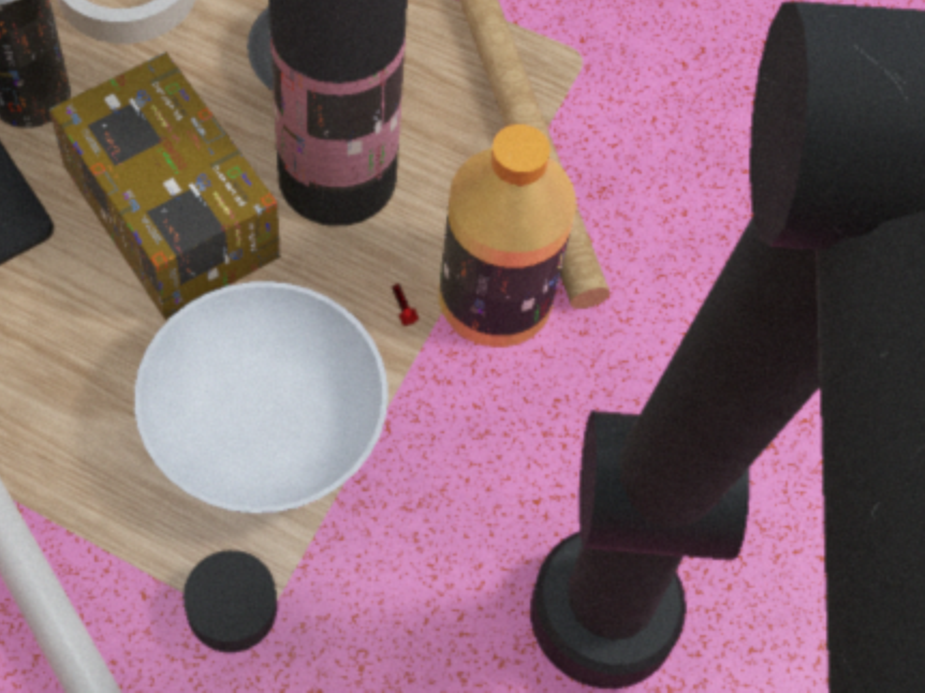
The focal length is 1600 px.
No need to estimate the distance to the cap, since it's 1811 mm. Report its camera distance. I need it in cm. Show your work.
Depth = 181.1 cm (given)
So the depth is 181.1 cm.
